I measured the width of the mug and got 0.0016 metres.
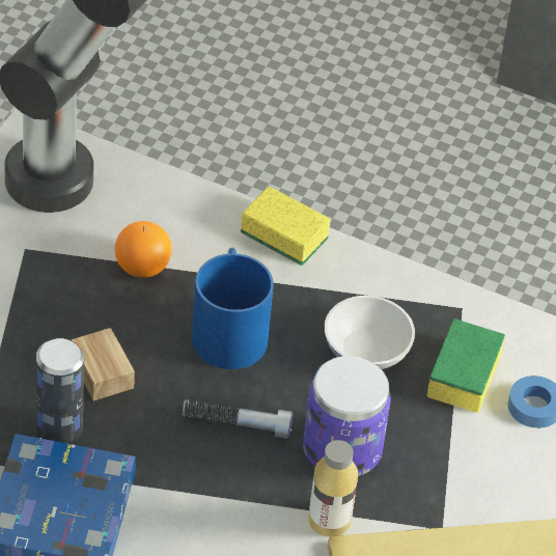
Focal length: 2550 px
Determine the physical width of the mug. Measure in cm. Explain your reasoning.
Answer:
0.0016 metres can't be right, so I'll go by the picture.
Depth ≈ 291.6 cm
Endpoints: (194, 304), (269, 312)
Size in pixels = sqrt((269 - 194)^2 + (312 - 304)^2) = 75 px
Real size = depth * size in pixels / focal length = 291.6 * 75 / 2550 = 8.6 cm
